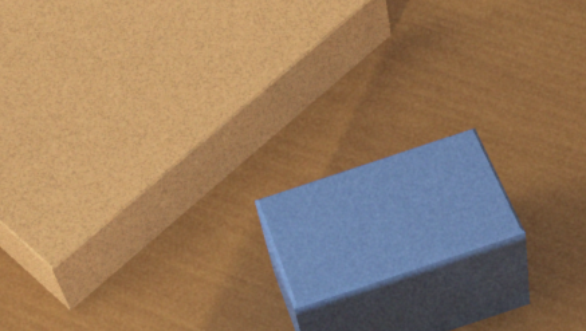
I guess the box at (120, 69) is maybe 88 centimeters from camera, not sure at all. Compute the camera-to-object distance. ~68.4 centimeters
